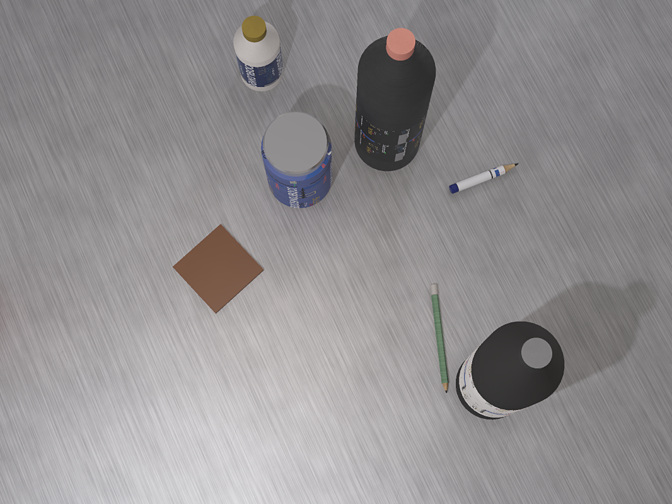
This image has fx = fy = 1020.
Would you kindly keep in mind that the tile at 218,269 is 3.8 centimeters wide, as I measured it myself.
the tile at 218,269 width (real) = 3.8 centimeters
